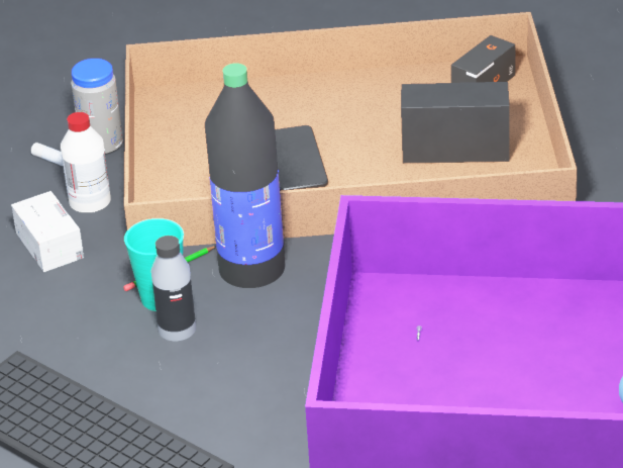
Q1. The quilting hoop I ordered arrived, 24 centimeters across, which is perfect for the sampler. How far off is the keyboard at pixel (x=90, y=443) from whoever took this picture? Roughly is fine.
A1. Approx. 246 centimeters

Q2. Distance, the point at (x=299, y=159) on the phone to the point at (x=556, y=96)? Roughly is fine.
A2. Approx. 40 centimeters

